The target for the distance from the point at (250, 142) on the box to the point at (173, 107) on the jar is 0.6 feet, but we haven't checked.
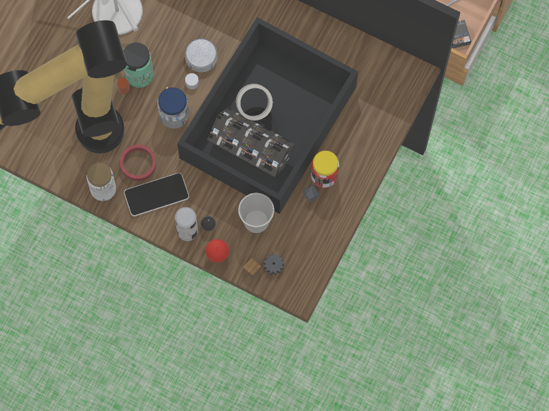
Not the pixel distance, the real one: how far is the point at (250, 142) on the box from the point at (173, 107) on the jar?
0.7 feet
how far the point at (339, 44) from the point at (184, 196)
1.9 feet
